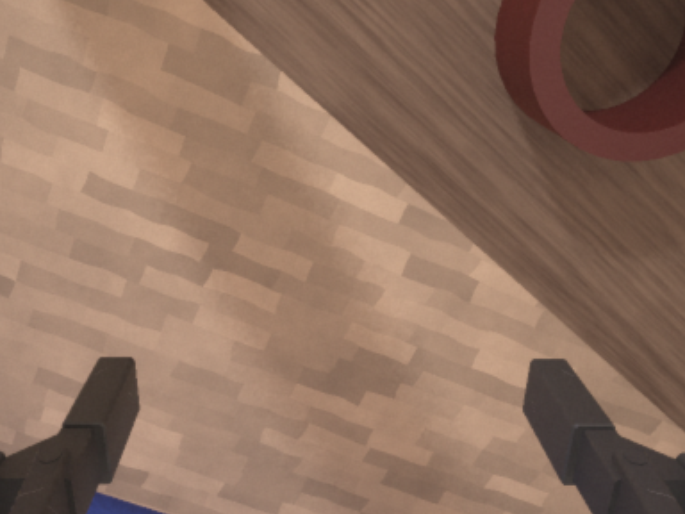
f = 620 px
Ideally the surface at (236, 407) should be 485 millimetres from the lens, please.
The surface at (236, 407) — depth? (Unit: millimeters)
372
